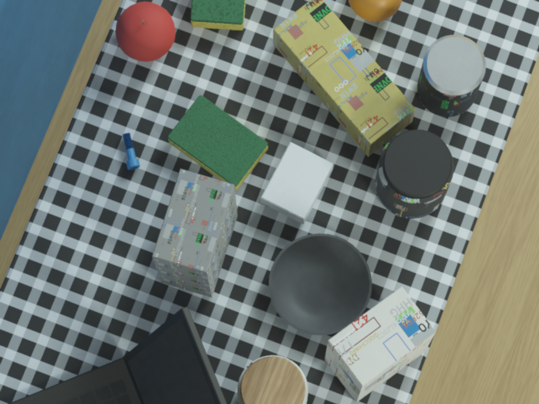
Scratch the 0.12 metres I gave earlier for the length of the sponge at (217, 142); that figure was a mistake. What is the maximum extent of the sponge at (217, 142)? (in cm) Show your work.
Distance ≈ 235.2 cm
Edges: (183, 117), (253, 168)
Size in the image = √((253 - 183)² + (168 - 117)²) = 87 px
Focal length ≈ 1950 px
Real size = distance × size in the image / focal length = 235.2 × 87 / 1950 = 10.5 cm
